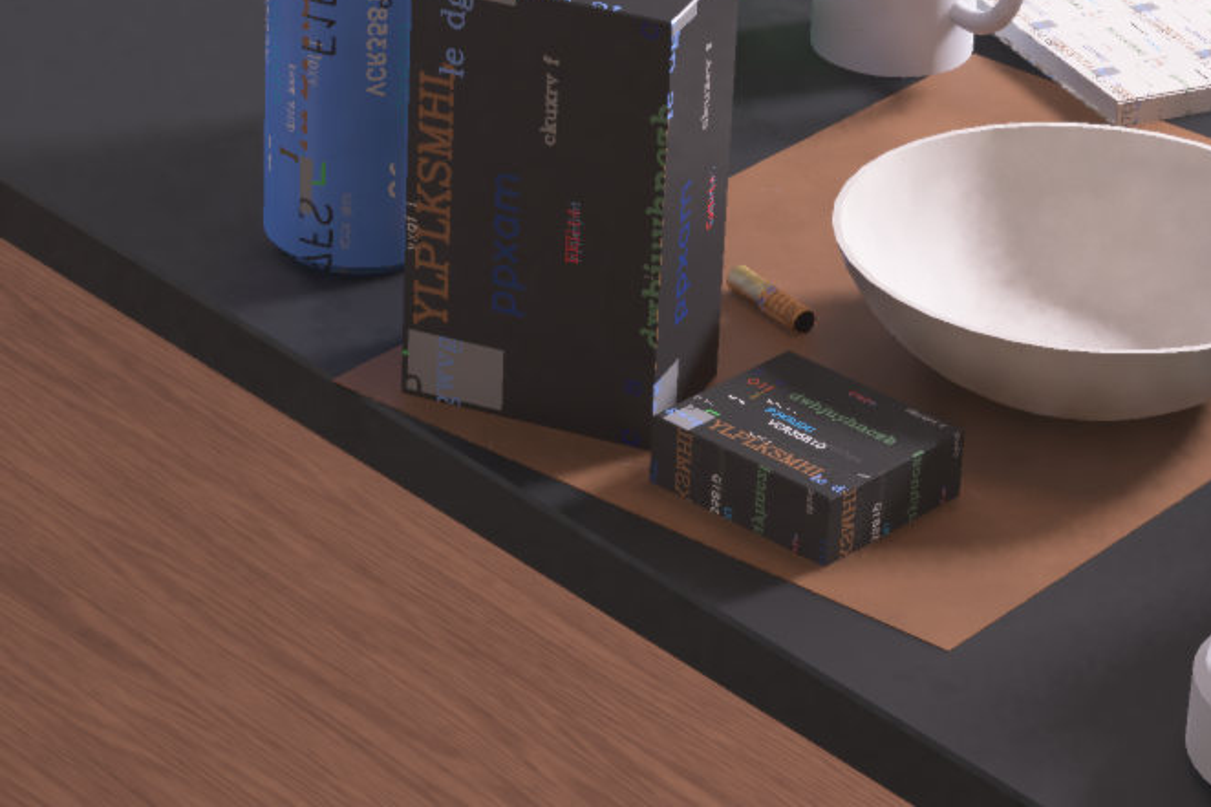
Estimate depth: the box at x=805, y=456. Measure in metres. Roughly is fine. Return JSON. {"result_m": 1.7}
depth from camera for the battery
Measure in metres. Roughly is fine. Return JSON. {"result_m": 1.9}
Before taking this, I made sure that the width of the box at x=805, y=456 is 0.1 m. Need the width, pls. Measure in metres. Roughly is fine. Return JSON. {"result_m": 0.1}
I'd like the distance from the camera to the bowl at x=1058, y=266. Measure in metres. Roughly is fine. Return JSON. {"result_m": 2}
